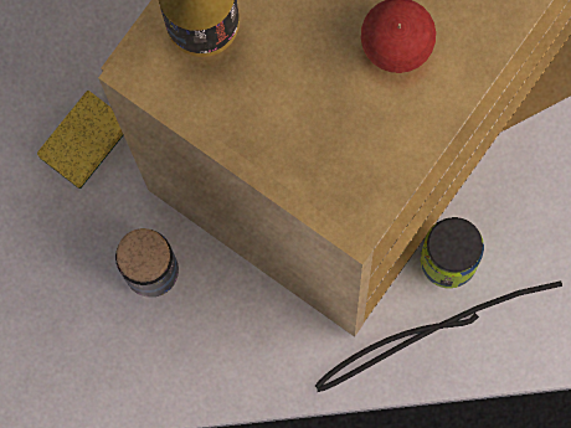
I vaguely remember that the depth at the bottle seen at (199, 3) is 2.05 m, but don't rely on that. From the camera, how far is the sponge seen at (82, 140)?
2.75 m

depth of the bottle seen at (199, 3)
2.02 m

